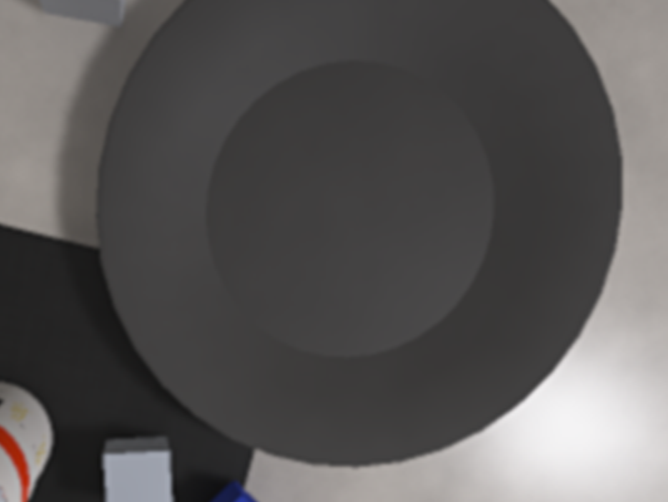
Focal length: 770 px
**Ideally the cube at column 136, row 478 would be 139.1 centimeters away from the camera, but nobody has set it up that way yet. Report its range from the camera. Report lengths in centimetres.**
32.8

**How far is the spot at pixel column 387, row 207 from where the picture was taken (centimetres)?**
38.6

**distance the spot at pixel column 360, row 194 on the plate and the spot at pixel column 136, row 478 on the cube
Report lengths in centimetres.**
16.9

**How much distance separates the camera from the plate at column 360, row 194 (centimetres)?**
38.2

